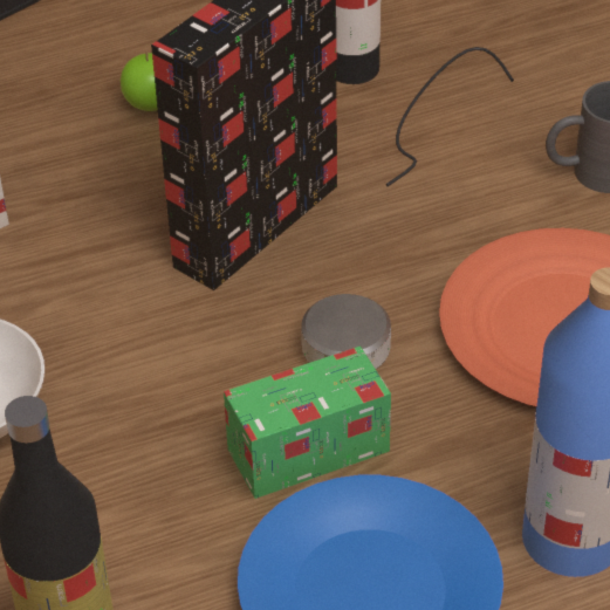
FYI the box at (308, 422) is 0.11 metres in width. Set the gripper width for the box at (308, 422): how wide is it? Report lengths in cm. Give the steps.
True span ≈ 11.0 cm, as given
There's nothing to calculate: the width is 11.0 cm.
